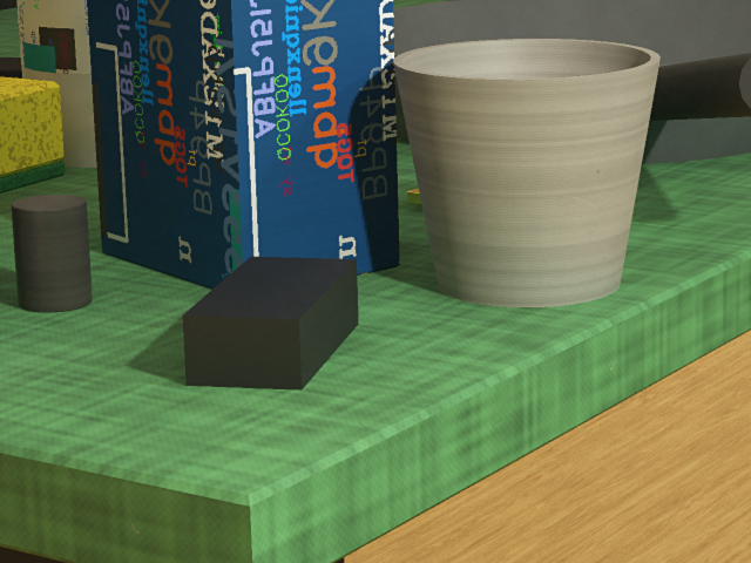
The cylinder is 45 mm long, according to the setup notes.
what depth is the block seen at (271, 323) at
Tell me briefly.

735 mm.

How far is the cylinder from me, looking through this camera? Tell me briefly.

The camera is 833 mm from the cylinder.

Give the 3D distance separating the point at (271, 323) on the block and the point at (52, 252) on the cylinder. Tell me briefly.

137 mm

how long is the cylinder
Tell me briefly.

According to the information above, 45 mm.

